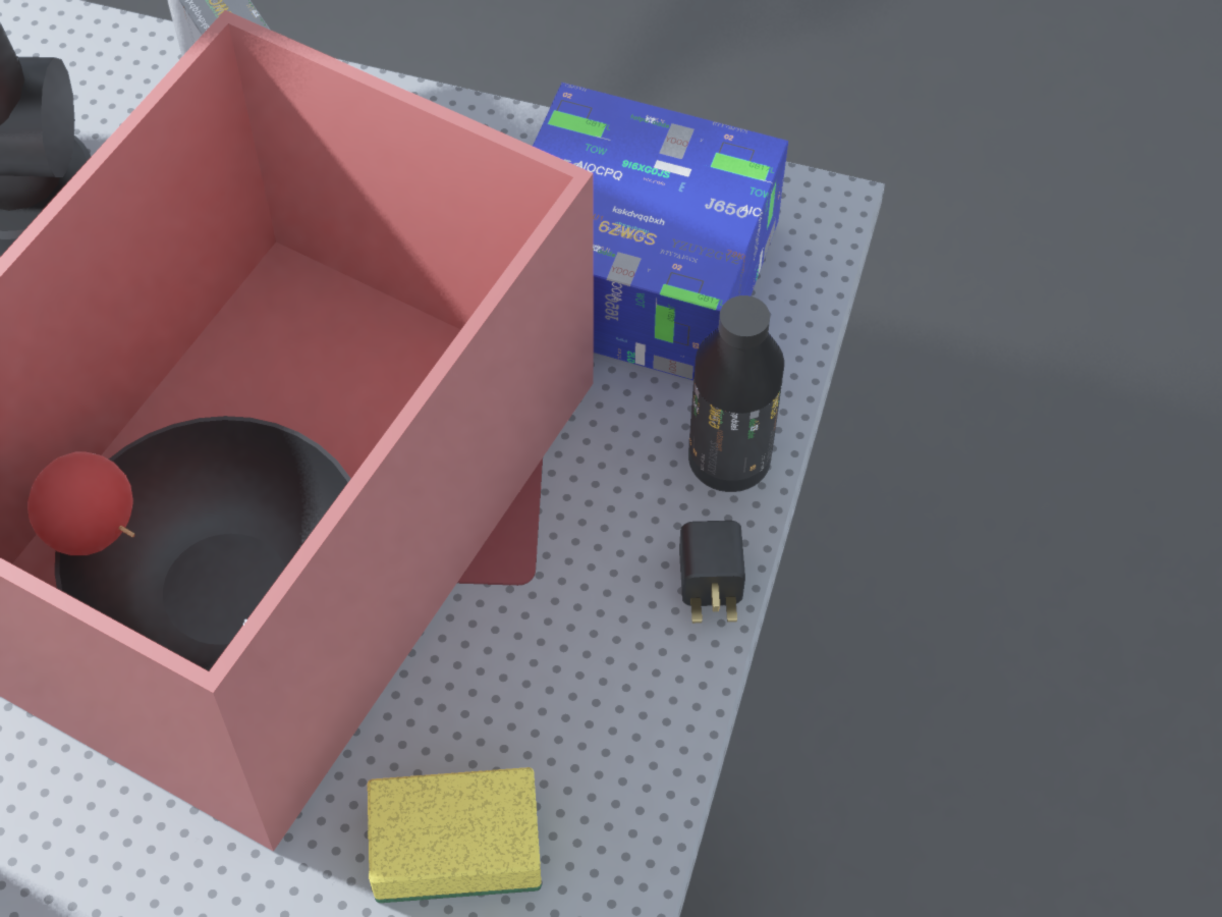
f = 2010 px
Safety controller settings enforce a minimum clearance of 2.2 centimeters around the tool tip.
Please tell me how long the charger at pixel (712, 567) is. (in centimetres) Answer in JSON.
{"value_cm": 6}
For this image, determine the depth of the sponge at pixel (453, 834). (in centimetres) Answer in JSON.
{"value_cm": 115}
